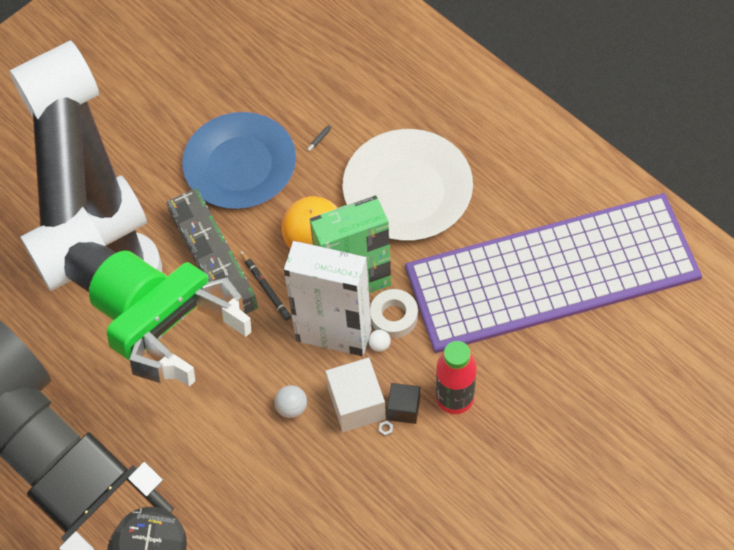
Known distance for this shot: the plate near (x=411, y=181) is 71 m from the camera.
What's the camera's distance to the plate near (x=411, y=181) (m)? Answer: I think there's been a mix-up: it looks like 2.01 m, not 71 m.
